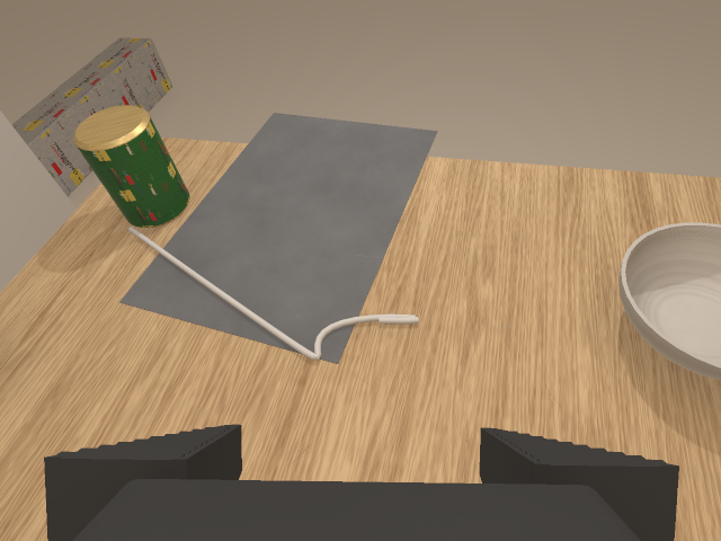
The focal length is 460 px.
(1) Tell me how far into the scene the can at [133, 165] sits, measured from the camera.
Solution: 45 centimeters
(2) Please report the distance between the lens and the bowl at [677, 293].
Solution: 38.2 centimeters
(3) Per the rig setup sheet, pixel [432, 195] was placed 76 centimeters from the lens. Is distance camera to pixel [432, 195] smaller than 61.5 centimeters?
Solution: nope
